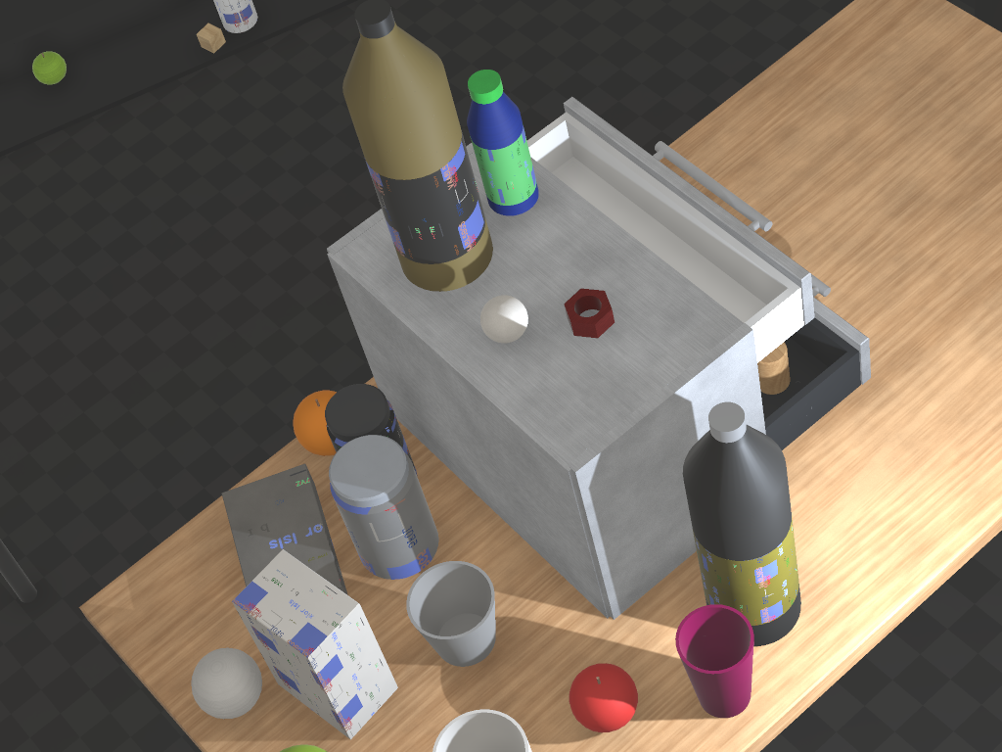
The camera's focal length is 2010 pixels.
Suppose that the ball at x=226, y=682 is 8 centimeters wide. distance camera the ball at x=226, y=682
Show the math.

Real size = 8.0 cm (from the question)
Edges: (191, 683), (261, 683)
Apparent size = 261 - 191 = 70 px
Depth = focal length * real size / apparent size = 2010 * 8.0 / 70 = 229.7 cm
